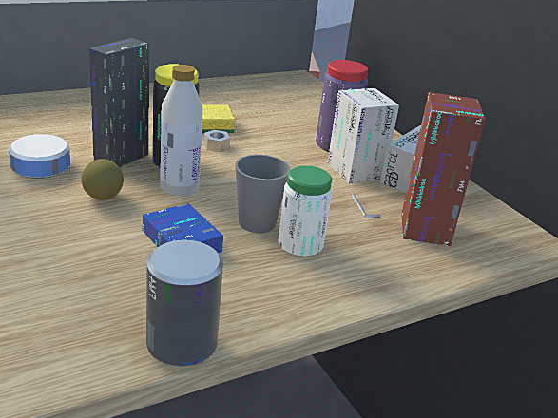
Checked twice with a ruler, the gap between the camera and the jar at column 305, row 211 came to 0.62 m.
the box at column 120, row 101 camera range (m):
0.73
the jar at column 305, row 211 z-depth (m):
0.62
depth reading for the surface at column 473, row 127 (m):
0.63
